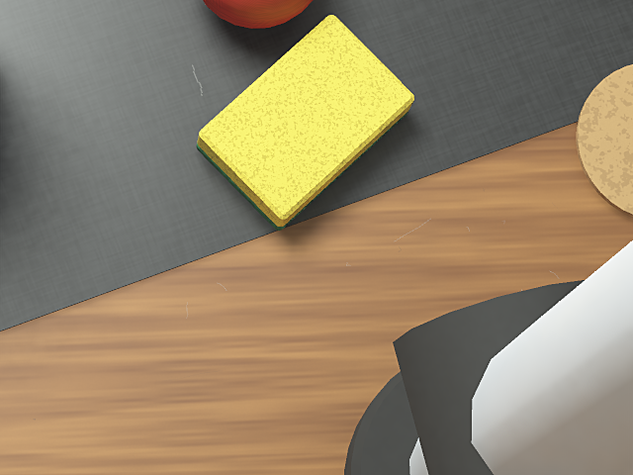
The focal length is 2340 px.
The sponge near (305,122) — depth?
about 115.6cm
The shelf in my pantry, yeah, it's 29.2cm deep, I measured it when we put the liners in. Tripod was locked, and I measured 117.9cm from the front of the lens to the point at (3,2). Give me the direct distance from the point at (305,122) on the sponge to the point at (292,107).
about 1cm
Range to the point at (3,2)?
117.9cm
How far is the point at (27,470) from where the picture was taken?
about 112.2cm
